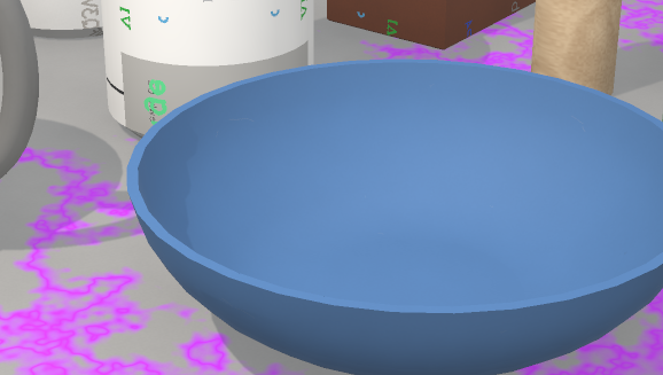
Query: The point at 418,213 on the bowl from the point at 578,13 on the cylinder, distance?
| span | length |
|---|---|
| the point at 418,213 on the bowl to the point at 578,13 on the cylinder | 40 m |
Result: About 0.126 m, going by the photo. Is 40 m a typo?
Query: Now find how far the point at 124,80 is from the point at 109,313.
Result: approximately 0.119 m
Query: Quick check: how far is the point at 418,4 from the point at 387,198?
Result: approximately 0.164 m
